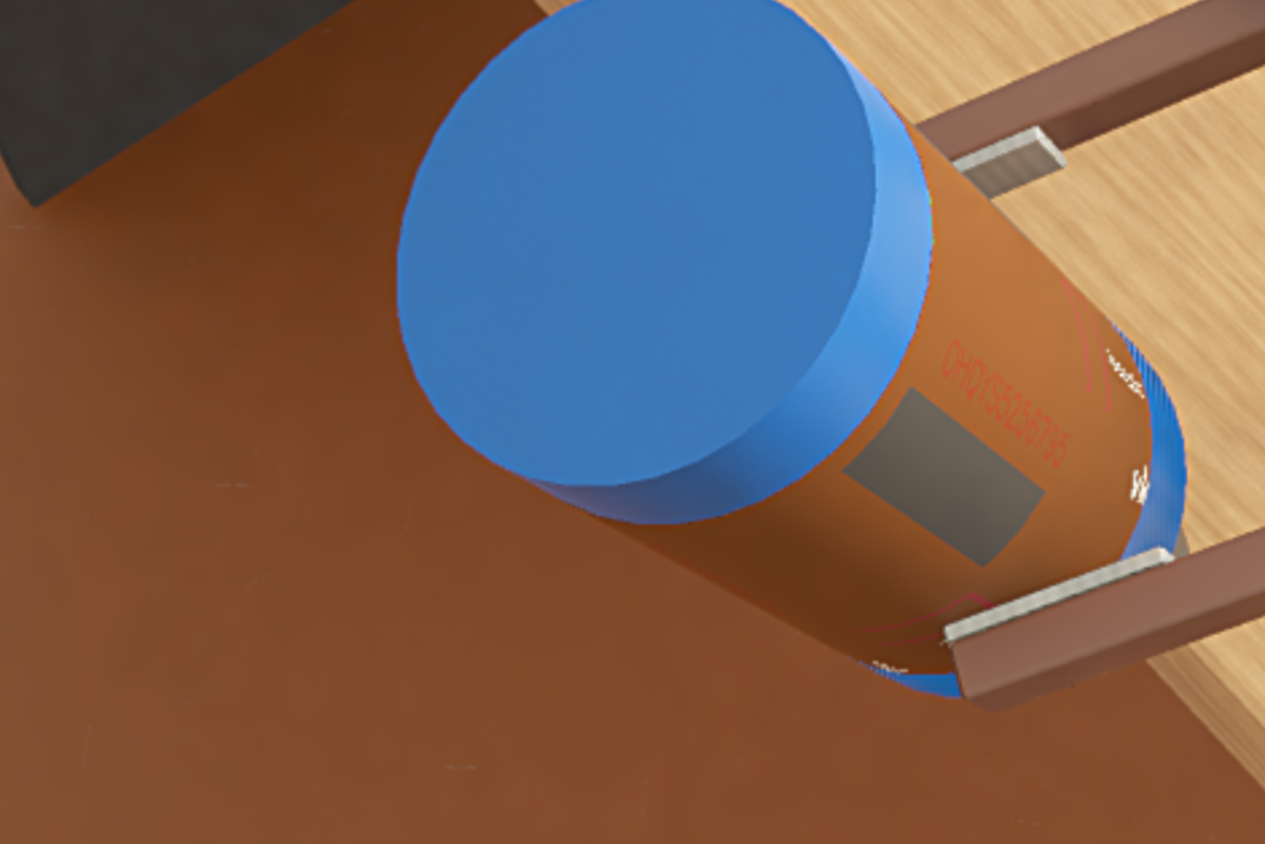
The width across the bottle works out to 5.5 cm.
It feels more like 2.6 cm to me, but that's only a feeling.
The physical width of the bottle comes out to 5.5 cm.
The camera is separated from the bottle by 29.2 cm.
